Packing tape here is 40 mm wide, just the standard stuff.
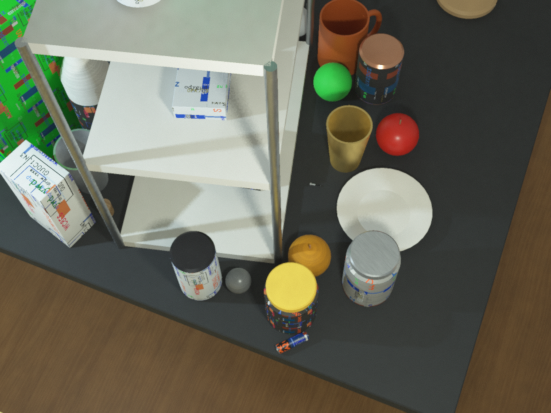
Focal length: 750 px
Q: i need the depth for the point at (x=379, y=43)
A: Approximately 1256 mm.
